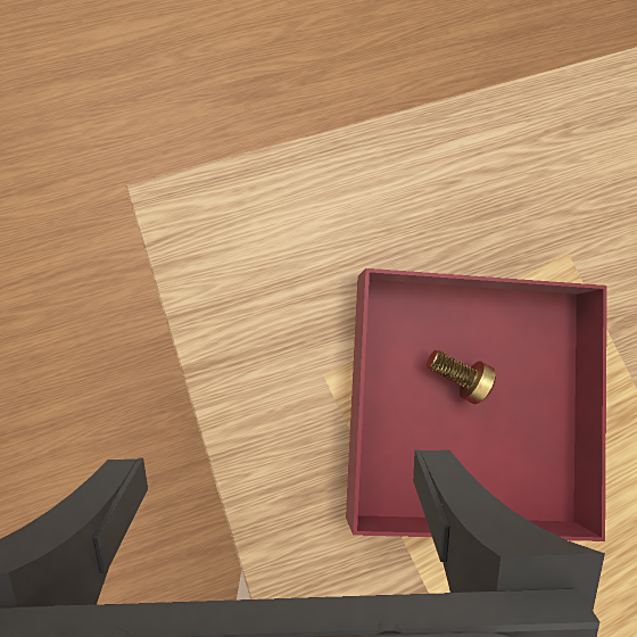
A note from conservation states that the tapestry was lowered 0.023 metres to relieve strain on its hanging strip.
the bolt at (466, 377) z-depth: 0.42 metres
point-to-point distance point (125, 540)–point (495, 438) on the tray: 1.108 metres
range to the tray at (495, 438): 0.447 metres
